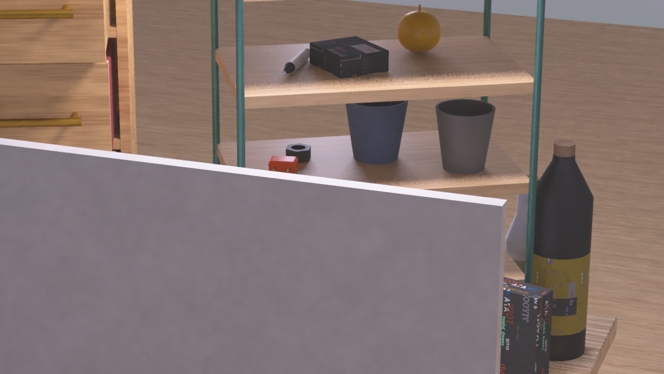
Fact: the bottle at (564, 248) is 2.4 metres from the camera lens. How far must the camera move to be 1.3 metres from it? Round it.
1.1 metres
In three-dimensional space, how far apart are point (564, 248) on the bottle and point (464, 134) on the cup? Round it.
About 0.2 metres
